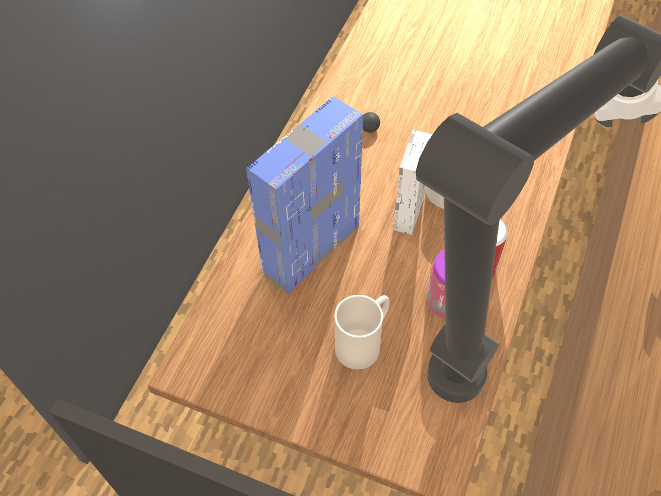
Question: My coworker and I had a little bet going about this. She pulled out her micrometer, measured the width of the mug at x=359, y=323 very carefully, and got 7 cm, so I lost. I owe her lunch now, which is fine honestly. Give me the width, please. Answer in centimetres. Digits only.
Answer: 7

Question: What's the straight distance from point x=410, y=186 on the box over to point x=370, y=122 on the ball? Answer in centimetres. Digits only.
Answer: 26

